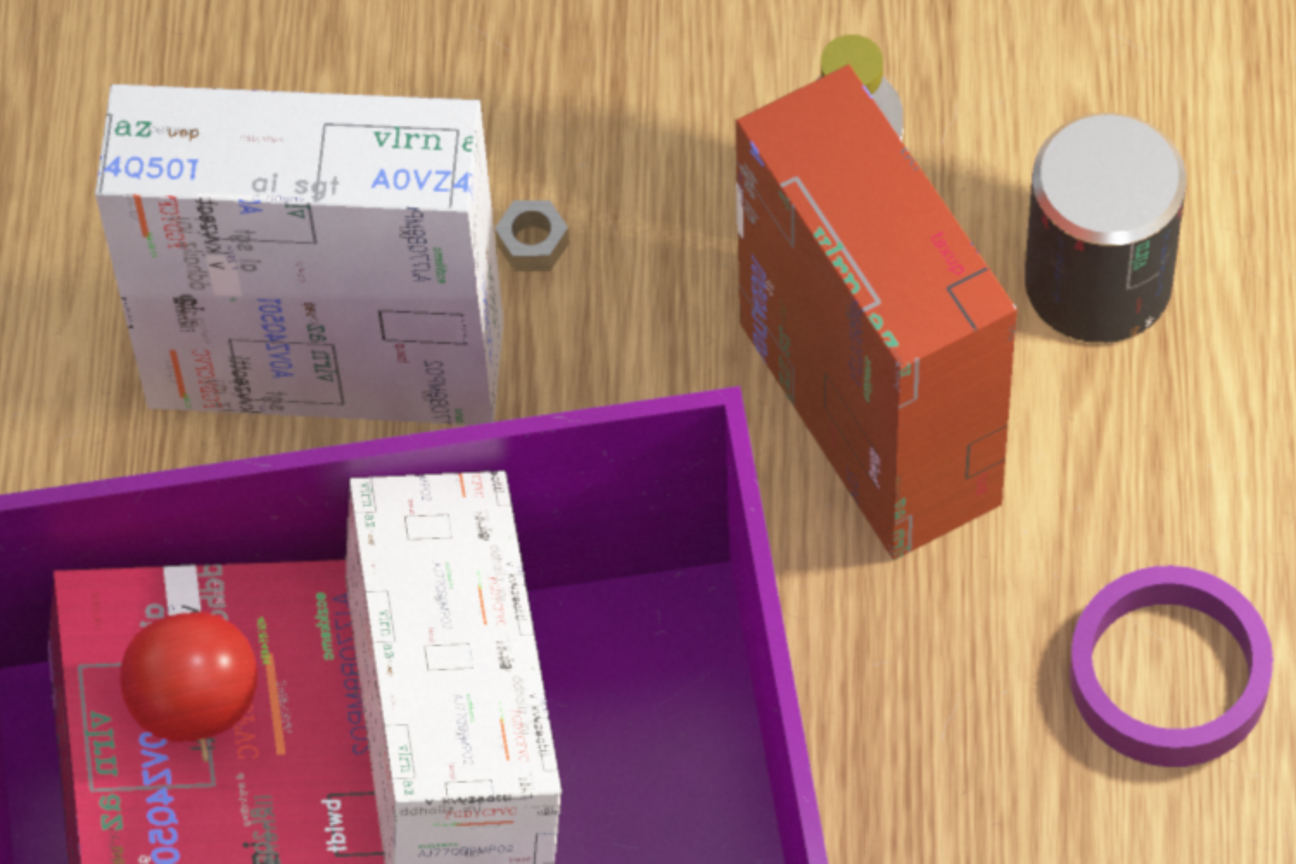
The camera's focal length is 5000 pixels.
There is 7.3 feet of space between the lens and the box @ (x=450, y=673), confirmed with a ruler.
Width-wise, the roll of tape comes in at 0.3 feet.
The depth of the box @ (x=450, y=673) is 7.3 feet.
